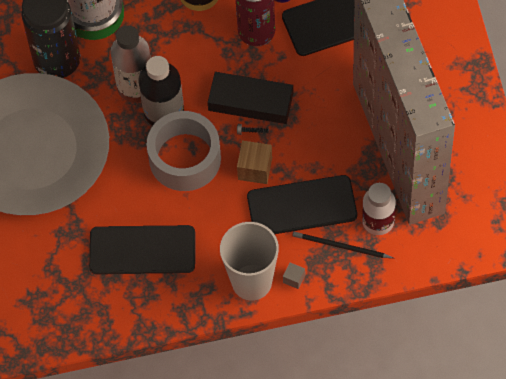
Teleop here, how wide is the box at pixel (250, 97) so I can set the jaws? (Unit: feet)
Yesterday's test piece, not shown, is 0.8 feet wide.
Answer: 0.2
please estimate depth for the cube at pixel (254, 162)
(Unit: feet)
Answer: 10.2
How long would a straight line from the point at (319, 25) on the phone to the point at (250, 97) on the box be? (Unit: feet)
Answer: 0.5
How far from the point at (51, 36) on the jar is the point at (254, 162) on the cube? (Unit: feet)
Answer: 1.1
